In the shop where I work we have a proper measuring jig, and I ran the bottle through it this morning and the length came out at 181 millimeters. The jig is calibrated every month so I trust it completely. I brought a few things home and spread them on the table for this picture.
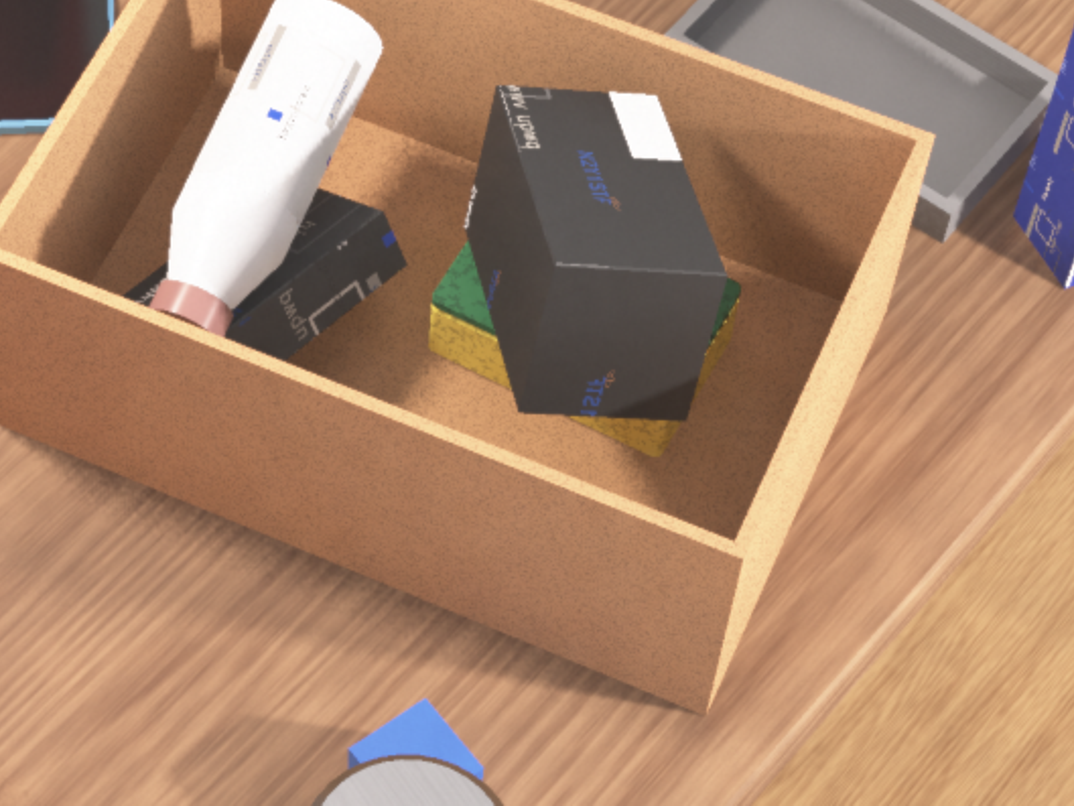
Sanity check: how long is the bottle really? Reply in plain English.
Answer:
Along its longest axis, the bottle measures 181 millimeters.
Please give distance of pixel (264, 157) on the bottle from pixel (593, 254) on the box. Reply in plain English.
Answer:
Taking depth into account, pixel (264, 157) on the bottle and pixel (593, 254) on the box are 188 millimeters apart.
